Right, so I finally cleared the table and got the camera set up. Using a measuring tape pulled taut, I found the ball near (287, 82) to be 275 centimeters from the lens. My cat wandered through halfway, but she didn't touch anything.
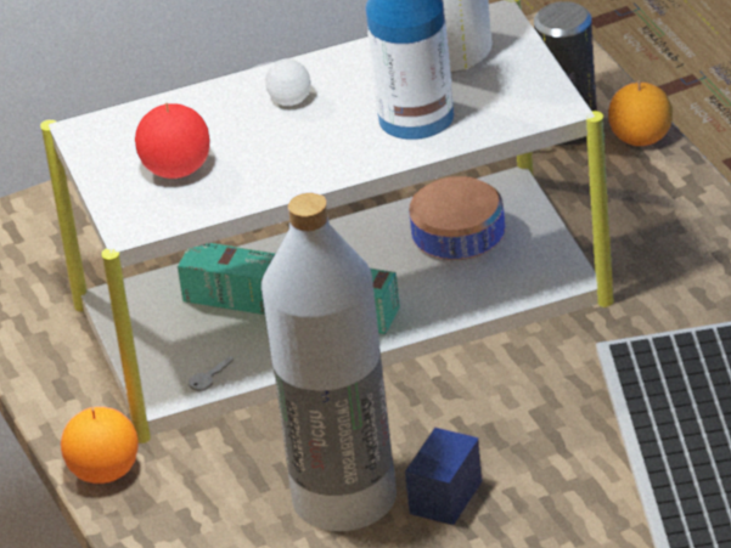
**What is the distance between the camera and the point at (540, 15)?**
295 centimeters

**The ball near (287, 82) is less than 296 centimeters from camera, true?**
yes

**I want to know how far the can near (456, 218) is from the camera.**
287 centimeters

